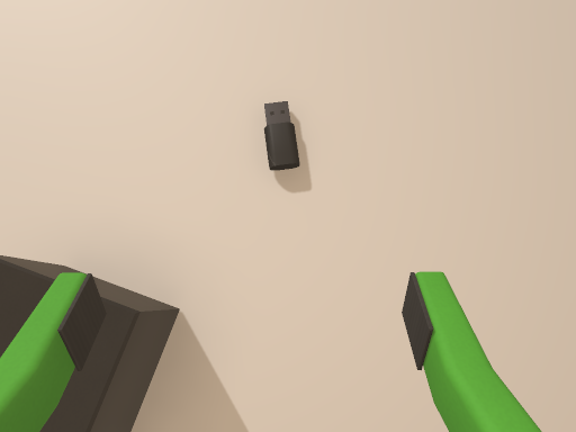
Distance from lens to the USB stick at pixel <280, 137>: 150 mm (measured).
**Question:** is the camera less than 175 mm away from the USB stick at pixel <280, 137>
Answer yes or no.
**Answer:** Yes

